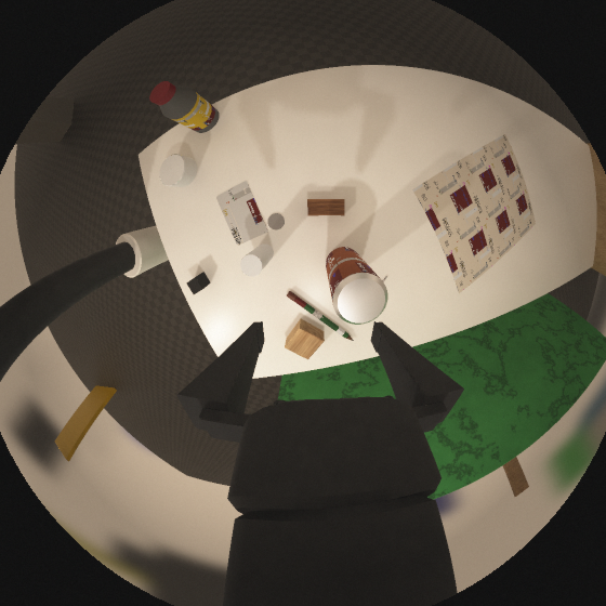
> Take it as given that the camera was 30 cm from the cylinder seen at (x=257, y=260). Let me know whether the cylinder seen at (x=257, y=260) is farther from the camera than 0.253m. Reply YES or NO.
YES
